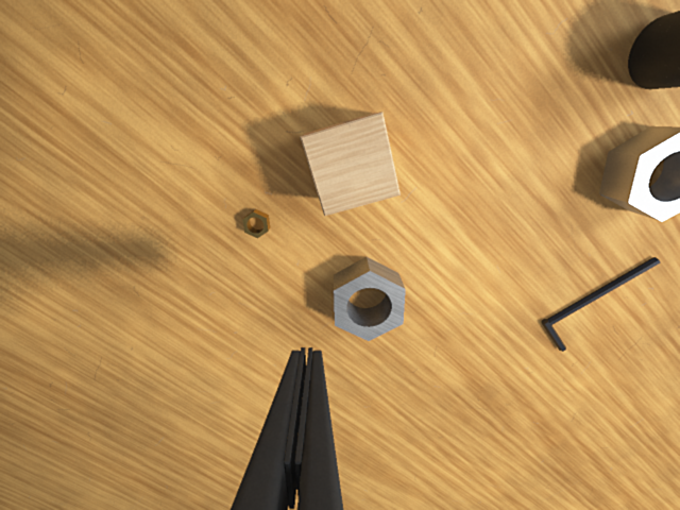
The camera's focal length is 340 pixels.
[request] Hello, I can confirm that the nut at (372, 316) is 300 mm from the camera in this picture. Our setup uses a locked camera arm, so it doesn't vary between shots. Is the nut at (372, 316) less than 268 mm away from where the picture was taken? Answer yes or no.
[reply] No
